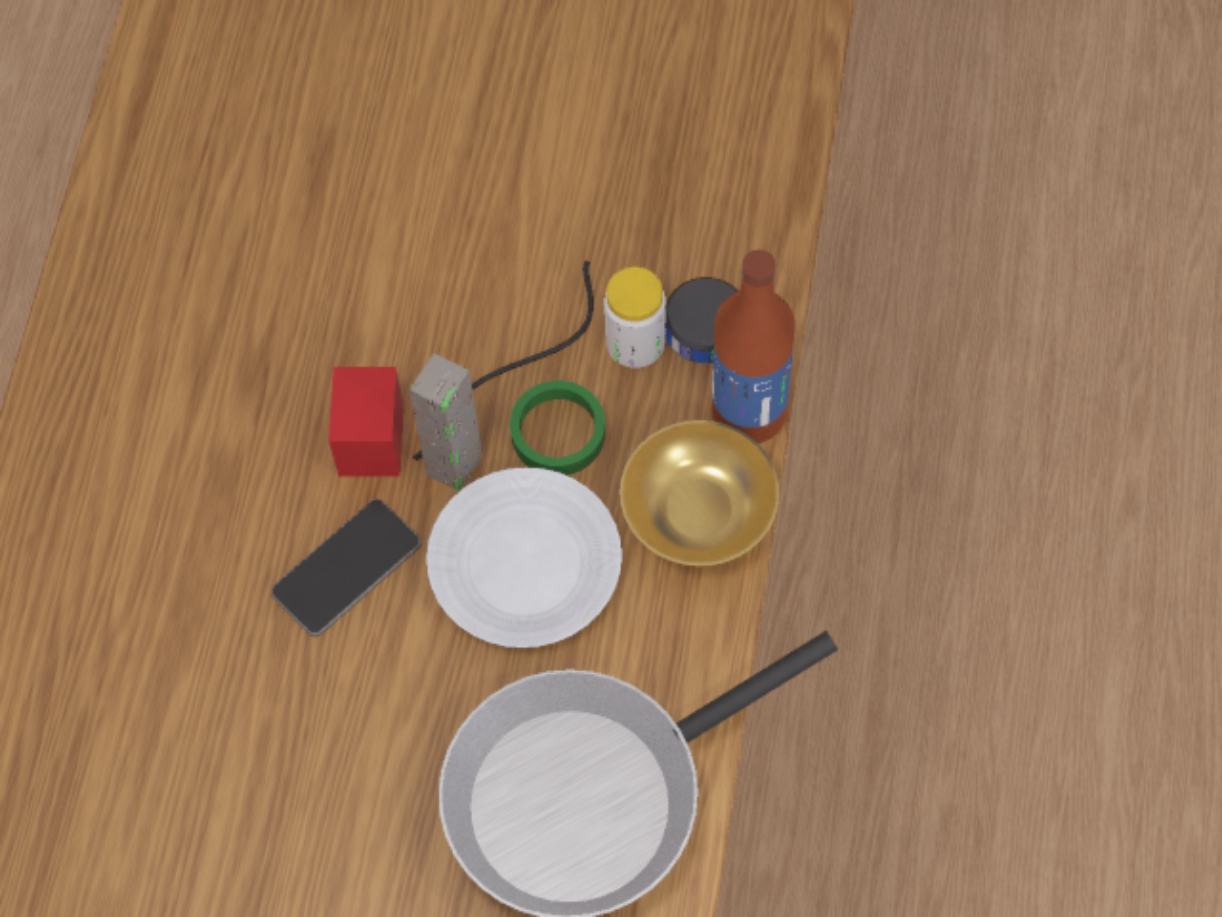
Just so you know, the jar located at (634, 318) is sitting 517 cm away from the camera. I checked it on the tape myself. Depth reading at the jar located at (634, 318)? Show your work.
Depth = 517.0 cm (given)
So the depth is 517.0 cm.
